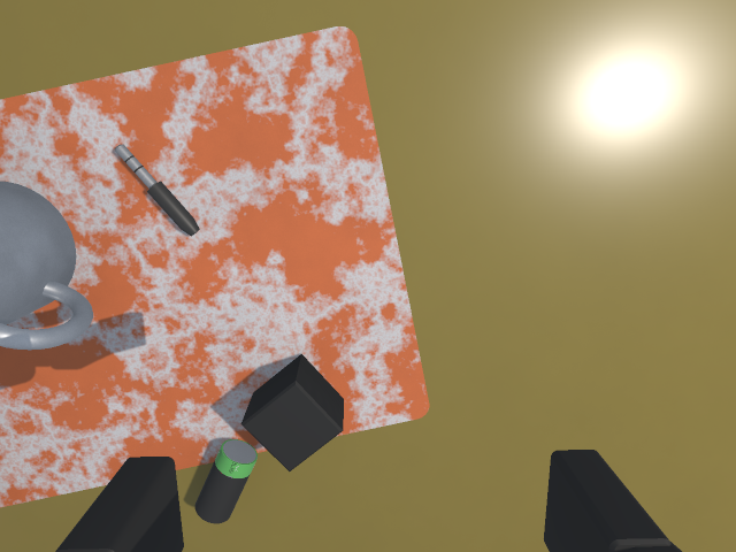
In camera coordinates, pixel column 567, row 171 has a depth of 31.3 centimetres.
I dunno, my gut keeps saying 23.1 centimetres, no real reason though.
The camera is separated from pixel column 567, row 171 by 31.3 centimetres.
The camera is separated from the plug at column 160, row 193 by 29.5 centimetres.
